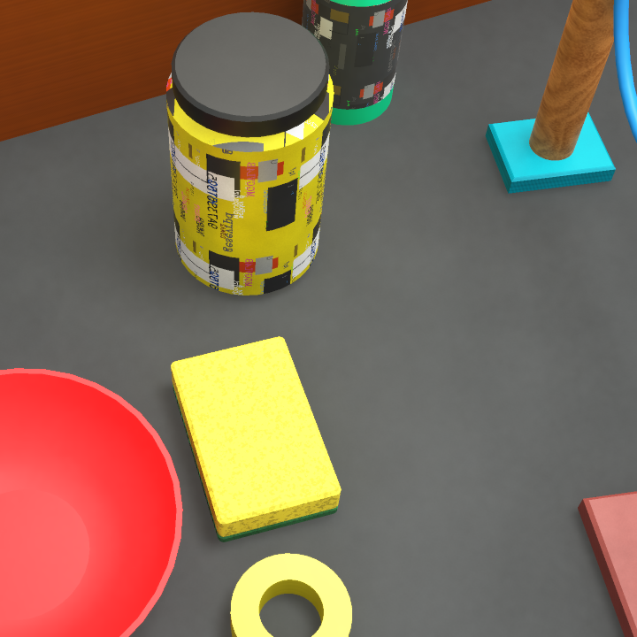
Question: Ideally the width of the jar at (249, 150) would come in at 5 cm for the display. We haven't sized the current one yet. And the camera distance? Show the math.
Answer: Actual size ≈ 8.5 cm
Opposite edges: (170, 153), (326, 153)
Size in the image = 326 - 170 = 156 px
Focal length ≈ 1110 px
Distance from the camera = focal length × actual size / size in the image = 1110 × 8.5 / 156 = 60.5 cm
